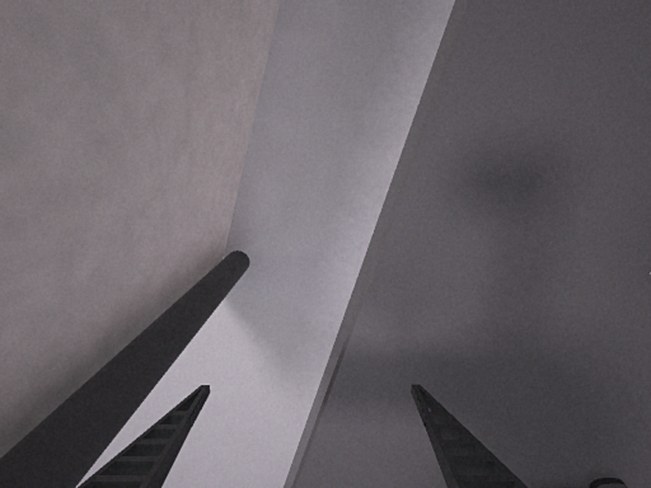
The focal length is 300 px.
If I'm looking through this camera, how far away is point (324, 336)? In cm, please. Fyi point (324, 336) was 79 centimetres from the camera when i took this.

79 centimeters

